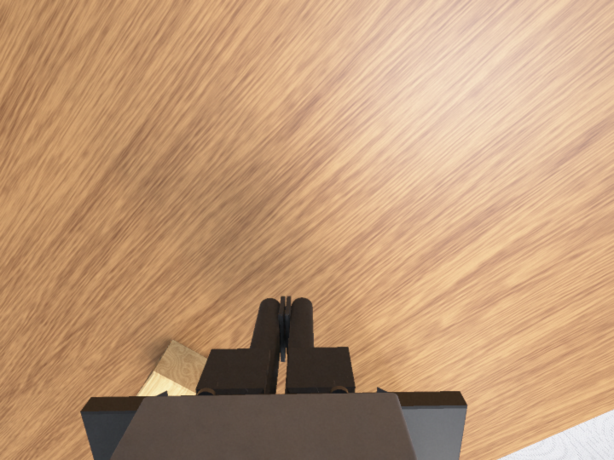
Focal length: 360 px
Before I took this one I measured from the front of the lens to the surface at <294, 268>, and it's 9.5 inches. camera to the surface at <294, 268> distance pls 9.5 inches.
